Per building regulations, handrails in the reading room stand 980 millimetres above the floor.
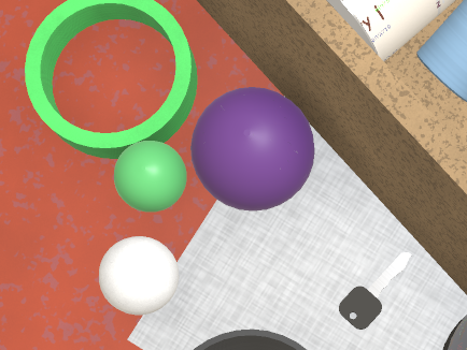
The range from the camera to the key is 580 millimetres.
